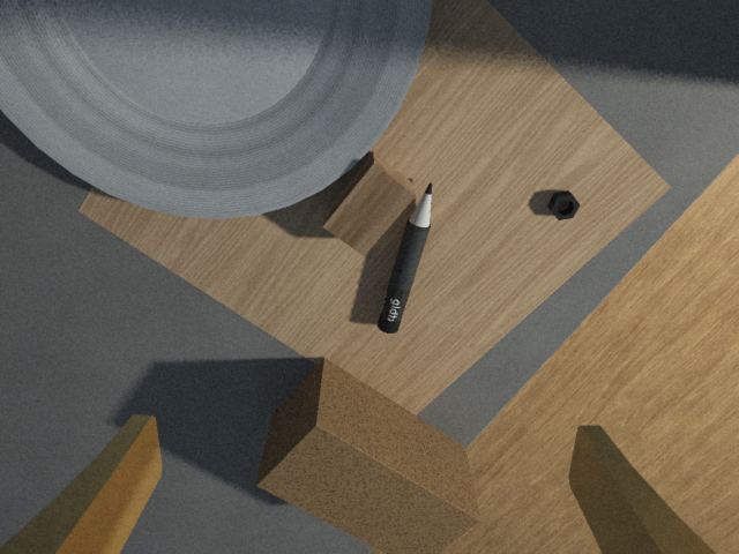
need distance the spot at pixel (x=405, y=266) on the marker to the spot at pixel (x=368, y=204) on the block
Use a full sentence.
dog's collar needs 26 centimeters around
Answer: The straight-line distance between the spot at pixel (x=405, y=266) on the marker and the spot at pixel (x=368, y=204) on the block is 5.4 centimeters.
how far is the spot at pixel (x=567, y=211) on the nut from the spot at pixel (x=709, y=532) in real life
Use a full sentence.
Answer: As the crow flies, the spot at pixel (x=567, y=211) on the nut to the spot at pixel (x=709, y=532) is 166.3 centimeters.
